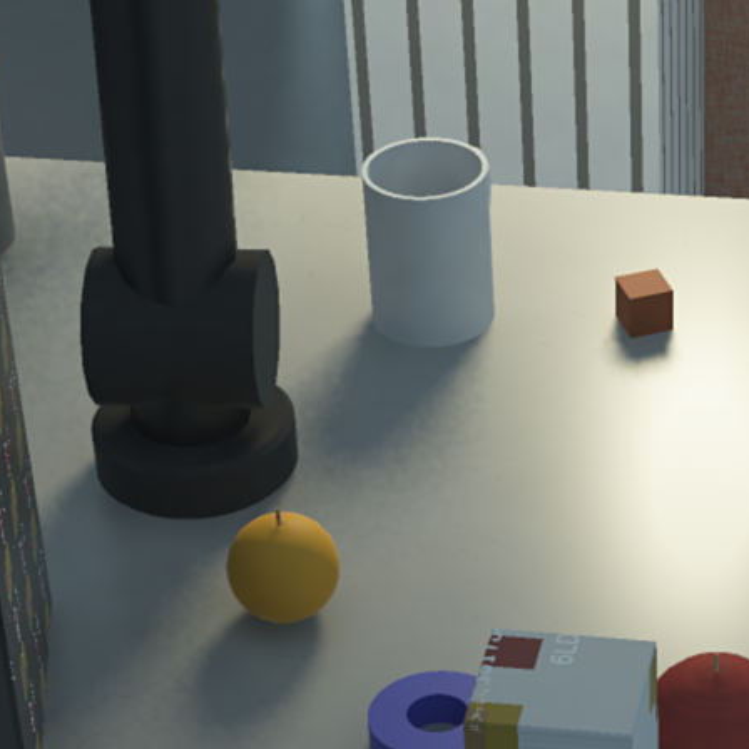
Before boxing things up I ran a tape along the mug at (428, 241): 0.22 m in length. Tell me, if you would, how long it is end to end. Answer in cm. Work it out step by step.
Physical size = 22.0 cm (your figure)
Answer: 22.0 cm
